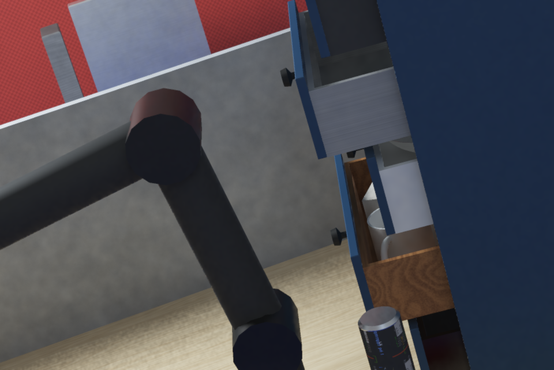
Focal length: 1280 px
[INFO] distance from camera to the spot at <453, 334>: 1.77 m.
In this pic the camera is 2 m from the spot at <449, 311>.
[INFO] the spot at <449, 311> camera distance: 2 m.
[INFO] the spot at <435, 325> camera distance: 1.97 m.
